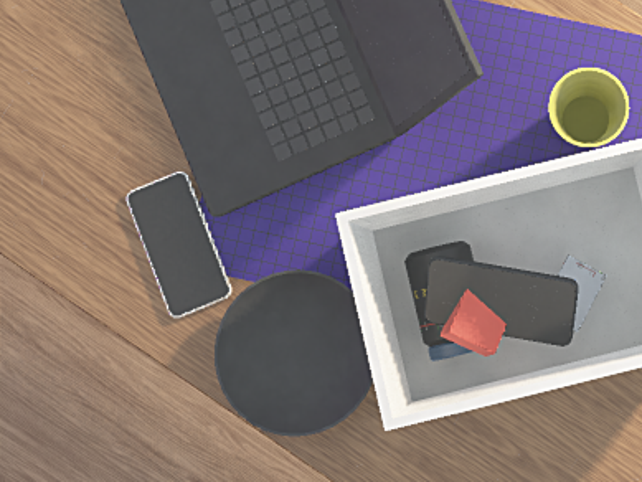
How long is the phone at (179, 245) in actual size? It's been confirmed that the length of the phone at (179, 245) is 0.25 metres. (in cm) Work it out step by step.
Physical size = 25.0 cm (given)
So the length is 25.0 cm.
